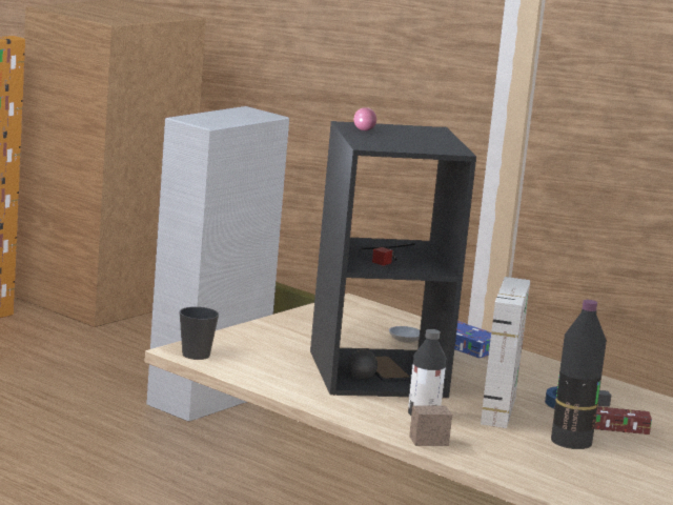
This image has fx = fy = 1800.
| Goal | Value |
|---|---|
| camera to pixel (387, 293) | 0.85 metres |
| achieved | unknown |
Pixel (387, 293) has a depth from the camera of 7.11 metres.
